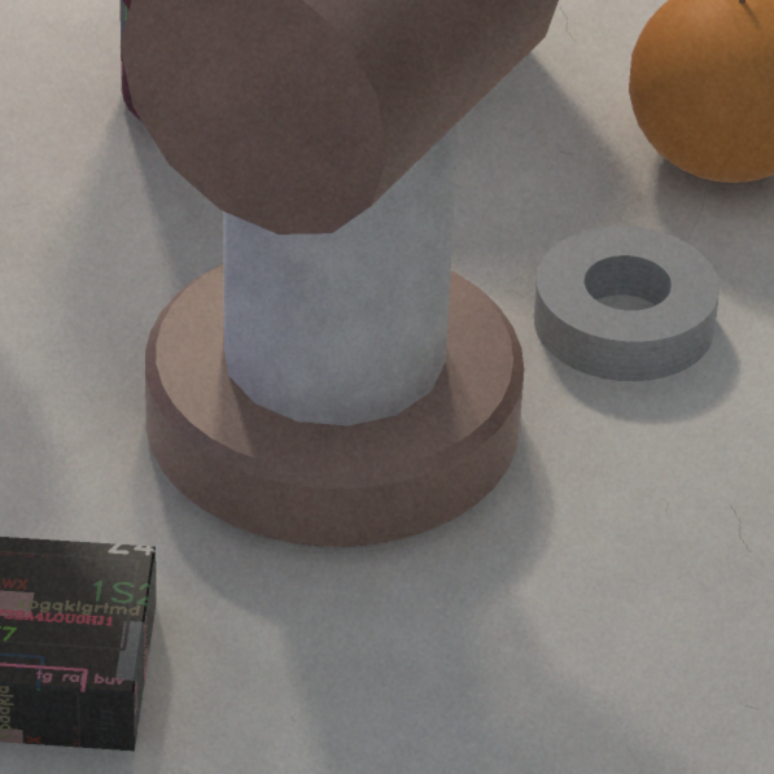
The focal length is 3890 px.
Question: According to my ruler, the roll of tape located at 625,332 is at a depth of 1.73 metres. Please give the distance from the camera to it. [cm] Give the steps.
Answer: Depth ≈ 173.0 cm, as given
So the depth is 173.0 cm.
